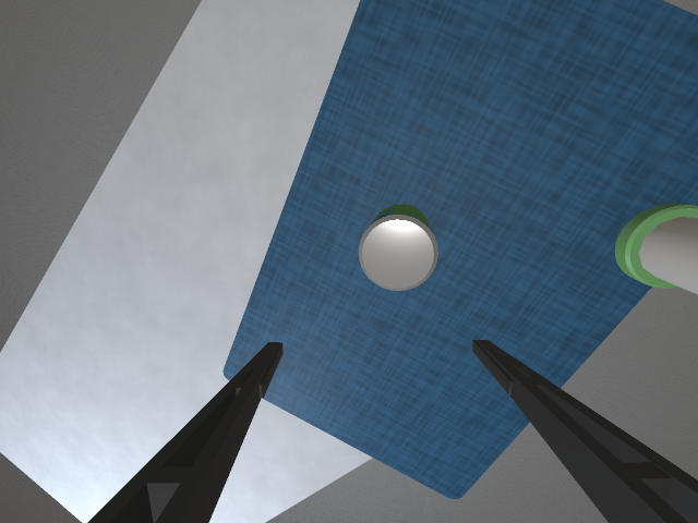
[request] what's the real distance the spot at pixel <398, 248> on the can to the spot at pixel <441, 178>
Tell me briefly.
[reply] Straight line: 0.133 m.
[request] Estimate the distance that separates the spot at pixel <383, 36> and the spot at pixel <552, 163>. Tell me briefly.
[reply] About 0.232 m apart.
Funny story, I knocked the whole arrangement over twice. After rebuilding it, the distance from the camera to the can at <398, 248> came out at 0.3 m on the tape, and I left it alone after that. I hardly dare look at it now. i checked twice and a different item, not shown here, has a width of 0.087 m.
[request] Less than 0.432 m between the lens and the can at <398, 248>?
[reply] yes
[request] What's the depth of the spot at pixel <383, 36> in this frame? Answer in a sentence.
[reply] That's 0.355 m.
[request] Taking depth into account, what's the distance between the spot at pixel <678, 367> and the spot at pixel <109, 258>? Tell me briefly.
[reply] Straight line: 1.876 m.
